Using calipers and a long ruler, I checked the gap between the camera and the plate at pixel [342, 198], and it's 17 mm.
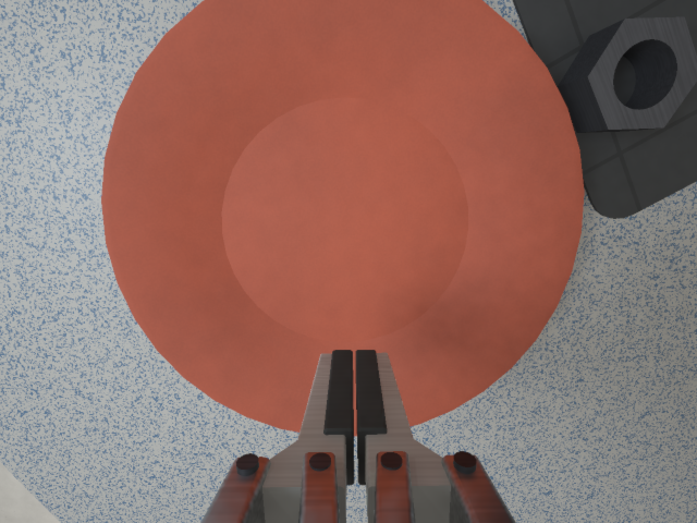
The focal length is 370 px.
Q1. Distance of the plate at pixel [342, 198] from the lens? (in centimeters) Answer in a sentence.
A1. I think there's been a mix-up: it looks like 16.9 cm, not 17 mm.

